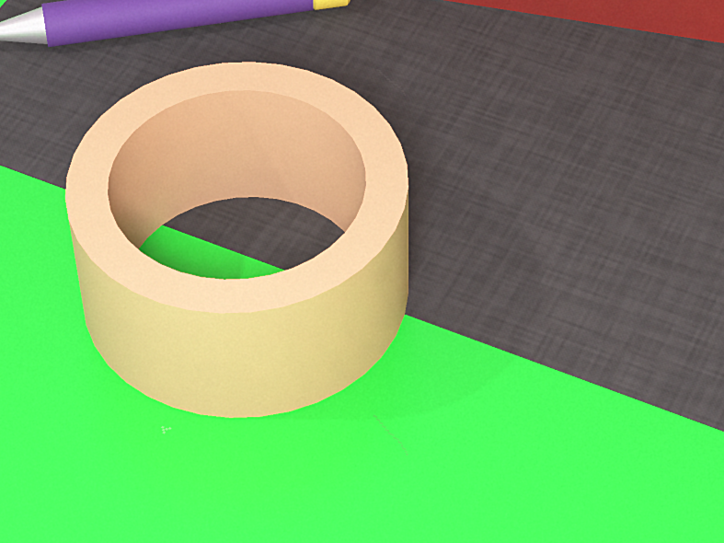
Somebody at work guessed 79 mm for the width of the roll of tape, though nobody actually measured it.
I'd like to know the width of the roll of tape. ~97 mm
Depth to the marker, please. ~777 mm
